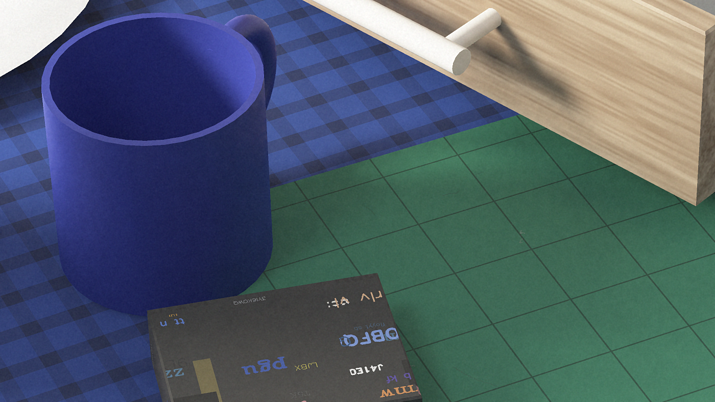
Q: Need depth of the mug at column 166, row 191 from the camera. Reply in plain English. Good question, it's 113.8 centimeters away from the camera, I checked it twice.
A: That's 113.8 centimeters.
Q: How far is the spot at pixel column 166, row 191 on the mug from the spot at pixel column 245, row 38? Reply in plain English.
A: Straight line: 8.9 centimeters.
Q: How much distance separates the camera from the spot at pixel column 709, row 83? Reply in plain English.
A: The depth is 115.5 centimeters.
